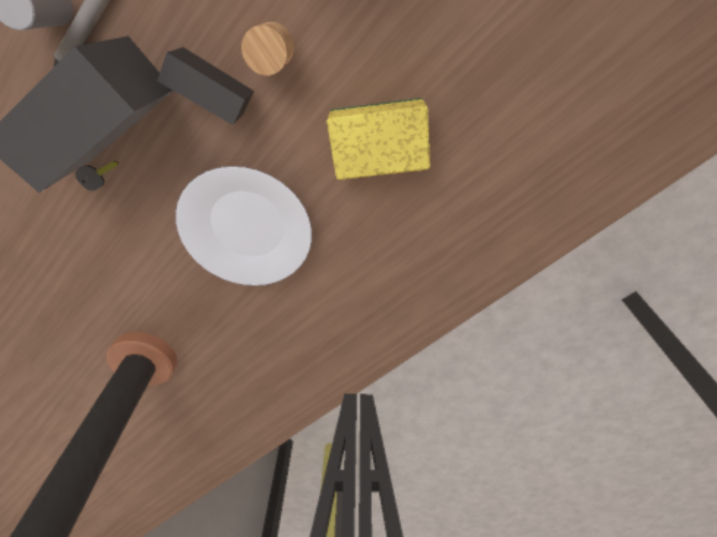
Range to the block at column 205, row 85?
366 millimetres
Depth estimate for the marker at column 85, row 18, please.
360 millimetres
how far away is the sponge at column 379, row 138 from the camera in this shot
390 millimetres
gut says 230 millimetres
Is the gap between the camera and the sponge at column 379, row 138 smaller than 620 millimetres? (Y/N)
Y
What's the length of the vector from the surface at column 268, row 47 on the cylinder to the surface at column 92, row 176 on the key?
251 millimetres
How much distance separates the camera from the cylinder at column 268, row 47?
344 millimetres
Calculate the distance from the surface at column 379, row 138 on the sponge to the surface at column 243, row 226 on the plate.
191 millimetres
